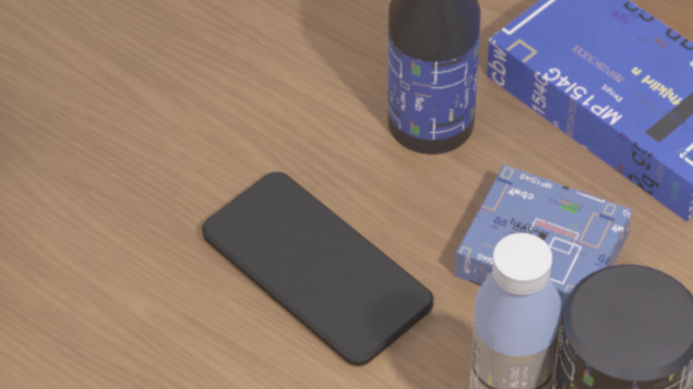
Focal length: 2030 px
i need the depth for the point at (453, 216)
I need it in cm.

About 124.9 cm.

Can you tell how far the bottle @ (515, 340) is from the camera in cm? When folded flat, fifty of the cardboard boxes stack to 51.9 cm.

About 107.3 cm.

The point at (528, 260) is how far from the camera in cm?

About 105.1 cm.

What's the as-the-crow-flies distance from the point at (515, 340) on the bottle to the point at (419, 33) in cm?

About 21.7 cm.

